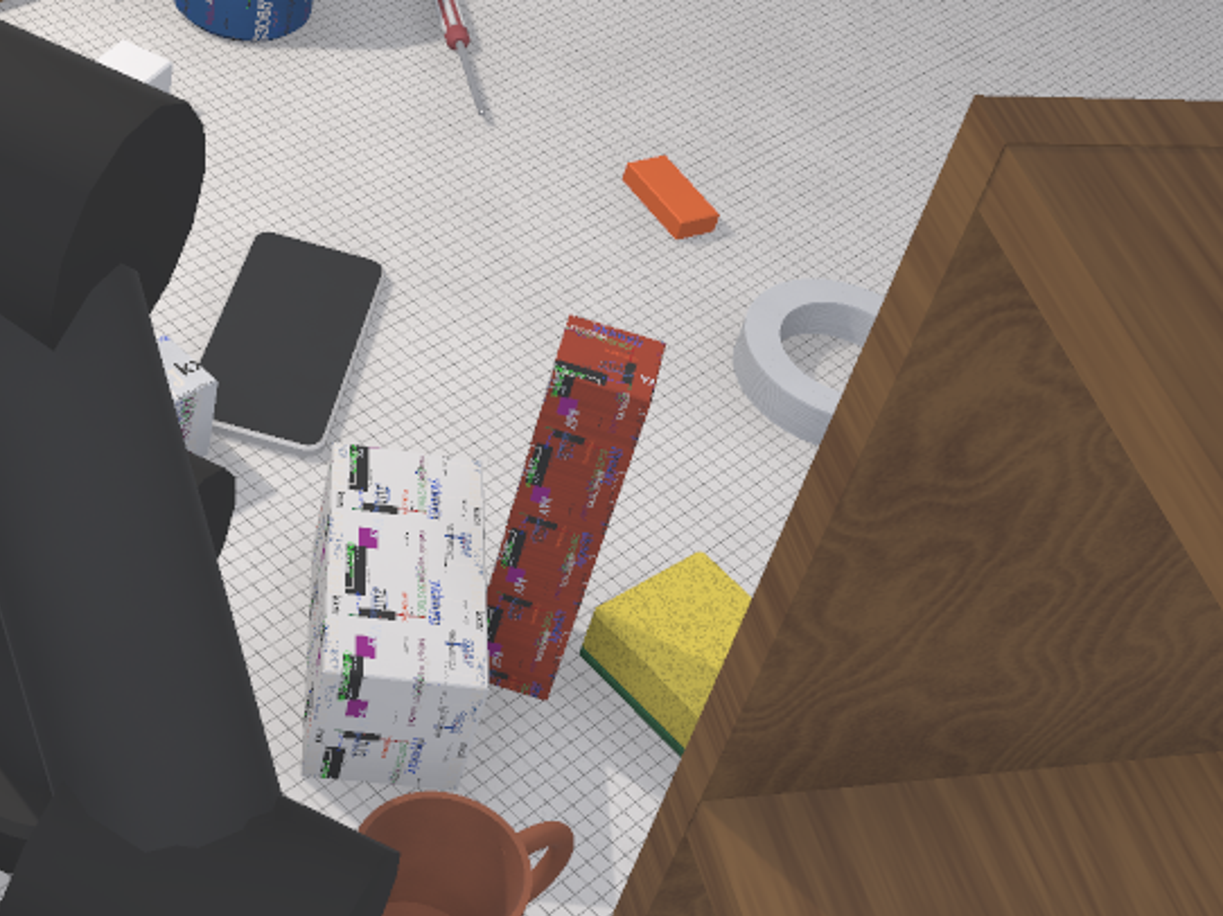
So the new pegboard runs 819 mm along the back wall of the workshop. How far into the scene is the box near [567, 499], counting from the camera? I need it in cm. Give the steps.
Real size ≈ 4.0 cm
Edge pixels: (516, 494), (608, 523)
Size in the image = √((608 − 516)² + (523 − 494)²) = 96 px
Focal length ≈ 2010 px
Distance from the camera = focal length × real size ÷ size in the image = 2010 × 4.0 ÷ 96 = 83.8 cm
